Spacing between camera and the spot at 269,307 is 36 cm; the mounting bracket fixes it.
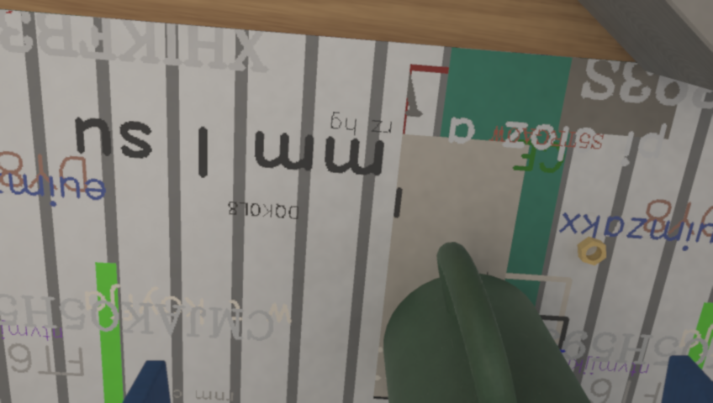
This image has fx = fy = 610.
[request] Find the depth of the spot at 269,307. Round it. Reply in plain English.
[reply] I'll go with the given 36 cm.
